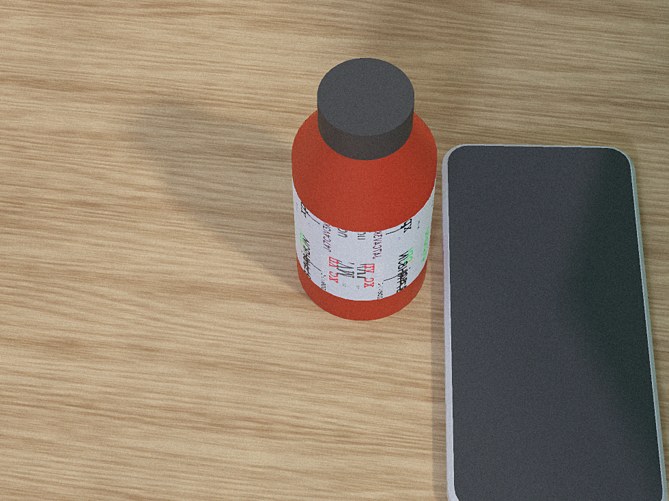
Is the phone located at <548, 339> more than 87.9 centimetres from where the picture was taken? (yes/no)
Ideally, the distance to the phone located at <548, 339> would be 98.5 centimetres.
no
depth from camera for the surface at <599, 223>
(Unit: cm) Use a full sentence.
The camera sees the surface at <599, 223> at a depth of 52.8 centimetres.
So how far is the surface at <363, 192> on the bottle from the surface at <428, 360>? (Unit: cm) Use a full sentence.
The surface at <363, 192> on the bottle and the surface at <428, 360> are 8.3 centimetres apart.
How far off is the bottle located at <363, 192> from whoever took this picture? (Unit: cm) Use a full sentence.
The camera depth at the bottle located at <363, 192> is 45.2 centimetres.
